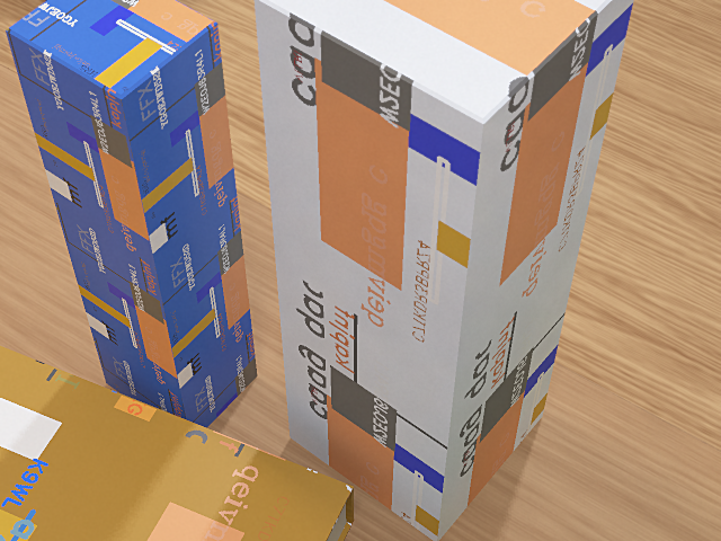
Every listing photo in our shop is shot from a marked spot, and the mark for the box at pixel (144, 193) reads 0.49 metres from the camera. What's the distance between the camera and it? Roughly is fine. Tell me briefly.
That's 0.49 metres.

